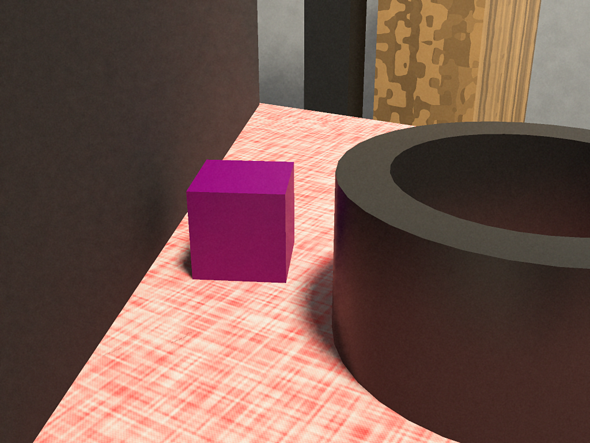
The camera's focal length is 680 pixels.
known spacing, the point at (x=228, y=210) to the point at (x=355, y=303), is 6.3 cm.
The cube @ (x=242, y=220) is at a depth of 21.7 cm.
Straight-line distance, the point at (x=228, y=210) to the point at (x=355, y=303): 6.3 cm.
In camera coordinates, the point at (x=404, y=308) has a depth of 15.3 cm.
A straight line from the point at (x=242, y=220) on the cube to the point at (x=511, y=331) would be 10.1 cm long.
